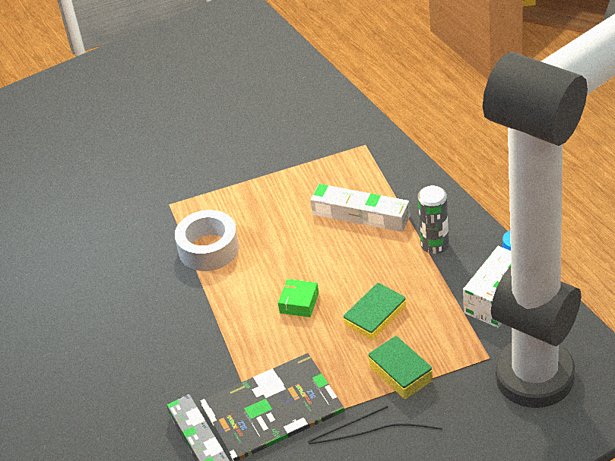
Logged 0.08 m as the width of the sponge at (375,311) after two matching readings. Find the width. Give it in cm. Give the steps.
Real size = 8.0 cm (from the question)
No estimate is needed, so the answer is 8.0 cm.
